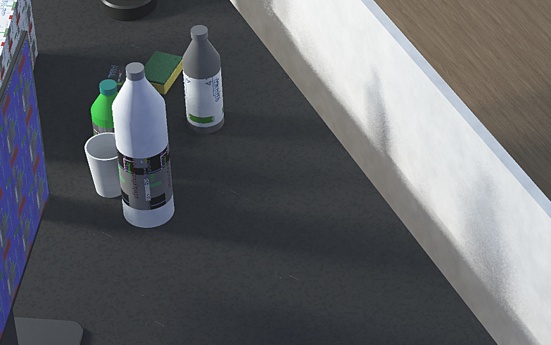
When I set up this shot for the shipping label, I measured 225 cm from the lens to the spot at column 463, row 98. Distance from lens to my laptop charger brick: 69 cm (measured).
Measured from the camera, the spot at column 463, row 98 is 225 cm away.
